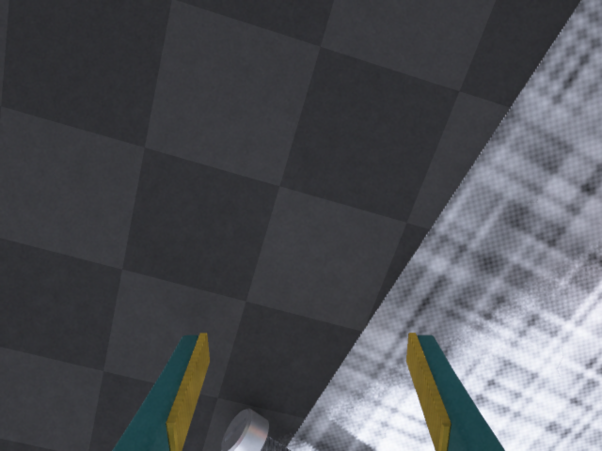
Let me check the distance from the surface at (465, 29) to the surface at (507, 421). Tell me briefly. 12.2 centimetres
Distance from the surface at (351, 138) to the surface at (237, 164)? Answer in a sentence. It's about 3.1 centimetres.
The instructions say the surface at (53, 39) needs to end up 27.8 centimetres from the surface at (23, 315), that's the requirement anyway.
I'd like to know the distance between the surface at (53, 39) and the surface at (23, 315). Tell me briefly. About 8 centimetres apart.
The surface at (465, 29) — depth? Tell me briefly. 11.2 centimetres from the camera.
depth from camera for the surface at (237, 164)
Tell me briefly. About 12.3 centimetres from the camera.
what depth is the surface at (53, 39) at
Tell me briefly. 11.2 centimetres.
